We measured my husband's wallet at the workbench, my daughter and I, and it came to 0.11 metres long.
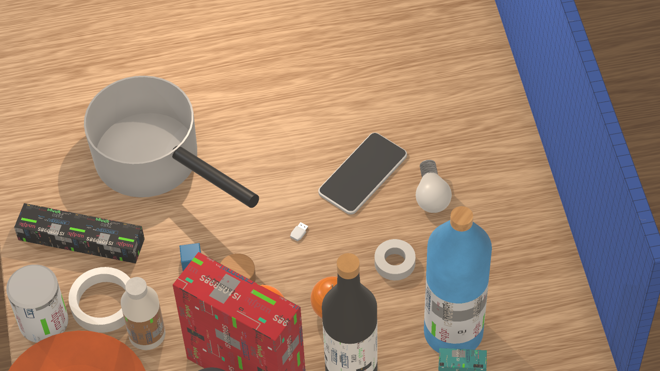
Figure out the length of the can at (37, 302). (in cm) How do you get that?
Depth ≈ 247.4 cm
Edge pixels: (24, 266), (49, 336)
Size in the image = sqrt((49 - 24)^2 + (336 - 266)^2) = 74 px
Focal length ≈ 1700 px
True size = depth * size in the image / focal length = 247.4 * 74 / 1700 = 10.8 cm
